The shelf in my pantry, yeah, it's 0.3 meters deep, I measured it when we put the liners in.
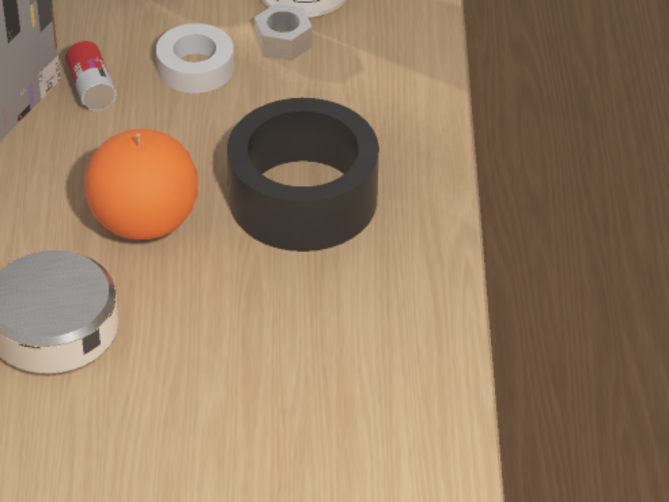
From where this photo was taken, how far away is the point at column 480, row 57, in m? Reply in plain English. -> It's 2.6 meters away.
